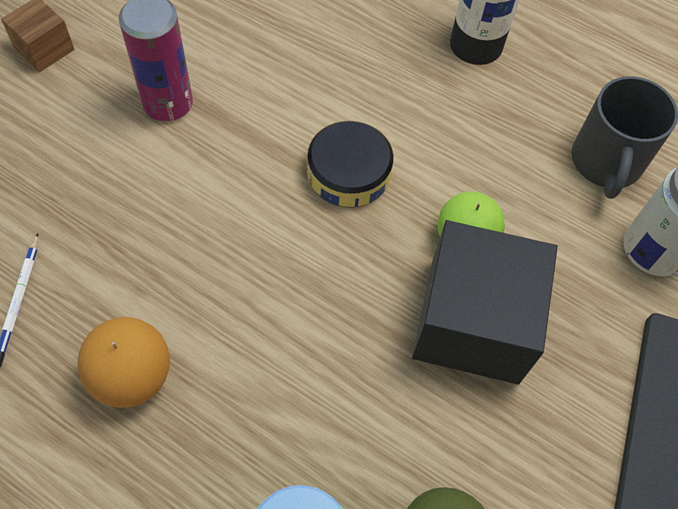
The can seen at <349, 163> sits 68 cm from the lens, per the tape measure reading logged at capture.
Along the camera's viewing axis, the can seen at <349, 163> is 68 cm out.
